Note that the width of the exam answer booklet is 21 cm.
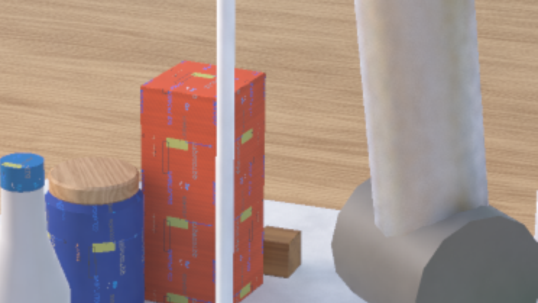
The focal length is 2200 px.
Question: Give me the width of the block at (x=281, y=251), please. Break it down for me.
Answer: Depth ≈ 184.8 cm
Edges: (263, 252), (300, 252)
Size in pixels = 300 - 263 = 37 px
Actual size = depth × size in pixels / focal length = 184.8 × 37 / 2200 = 3.1 cm
